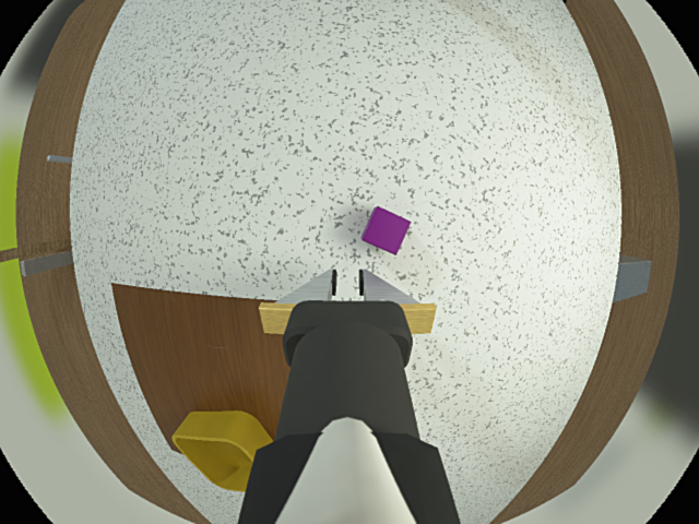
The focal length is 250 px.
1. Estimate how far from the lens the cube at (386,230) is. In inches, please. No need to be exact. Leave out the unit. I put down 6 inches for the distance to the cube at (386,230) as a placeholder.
7
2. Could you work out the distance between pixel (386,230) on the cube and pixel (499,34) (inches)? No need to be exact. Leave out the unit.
12
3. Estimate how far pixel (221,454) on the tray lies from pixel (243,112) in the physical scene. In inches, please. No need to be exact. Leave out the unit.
18
